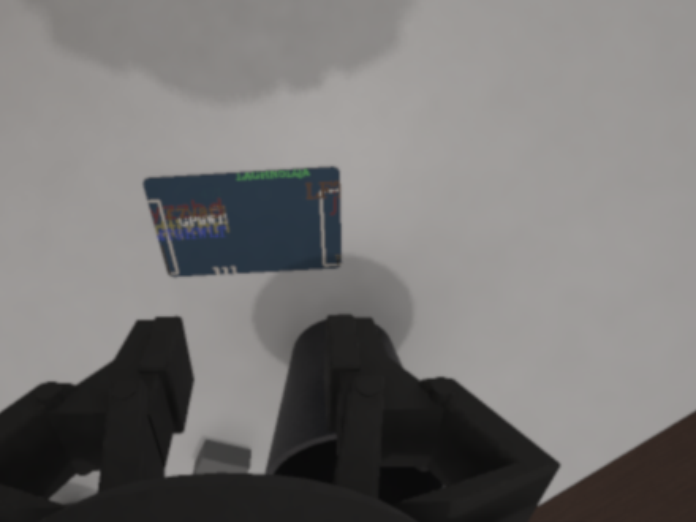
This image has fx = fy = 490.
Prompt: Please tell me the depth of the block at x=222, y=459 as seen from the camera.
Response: 0.31 m

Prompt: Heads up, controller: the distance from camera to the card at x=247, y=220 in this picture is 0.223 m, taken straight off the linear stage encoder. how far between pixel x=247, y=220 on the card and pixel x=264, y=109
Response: 0.052 m

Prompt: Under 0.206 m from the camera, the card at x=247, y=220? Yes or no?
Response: no

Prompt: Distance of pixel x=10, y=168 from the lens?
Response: 0.199 m

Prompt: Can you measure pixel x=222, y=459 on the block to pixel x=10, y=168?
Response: 0.211 m

